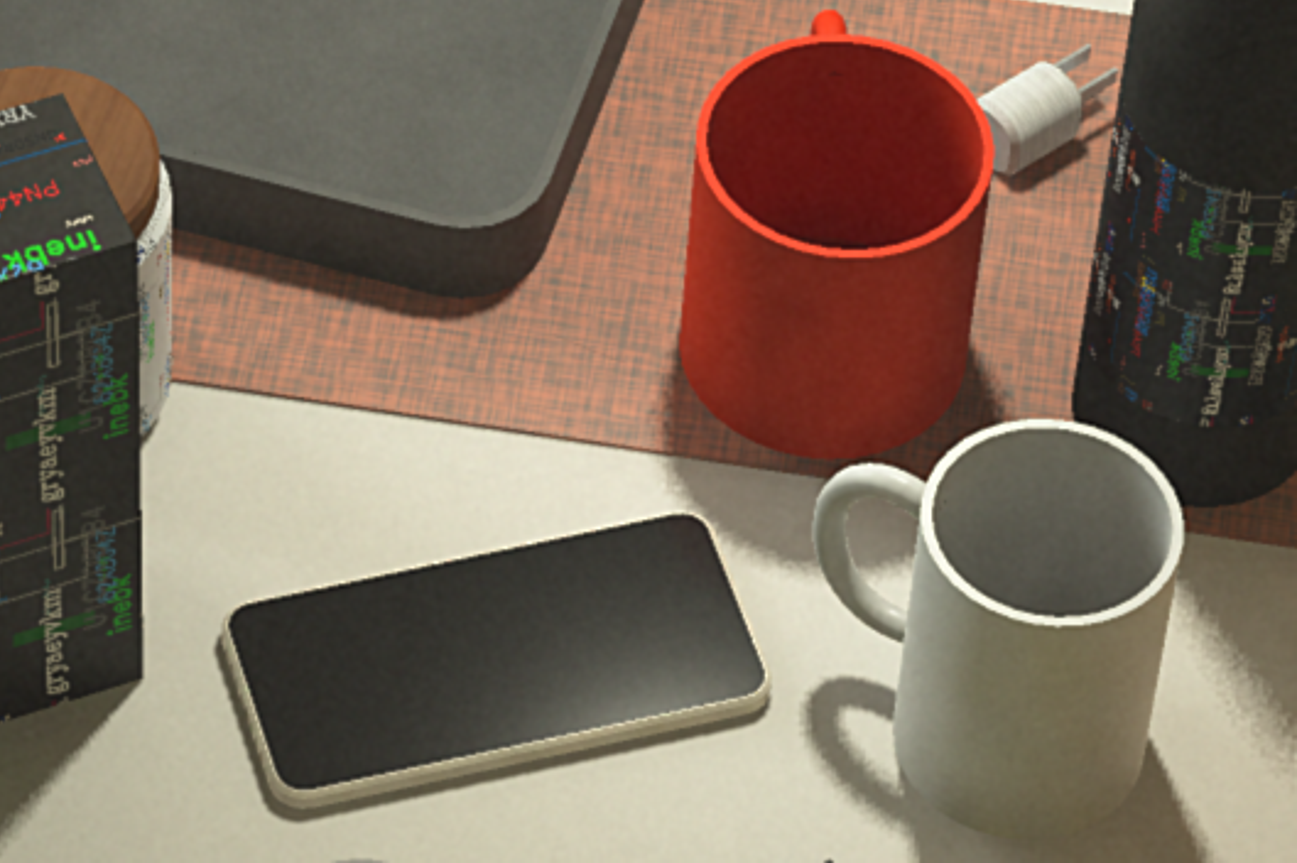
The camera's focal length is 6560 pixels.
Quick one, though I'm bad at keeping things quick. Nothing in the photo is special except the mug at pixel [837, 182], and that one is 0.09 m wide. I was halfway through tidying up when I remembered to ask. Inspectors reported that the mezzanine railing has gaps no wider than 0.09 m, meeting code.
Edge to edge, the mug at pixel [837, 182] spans 0.09 m.
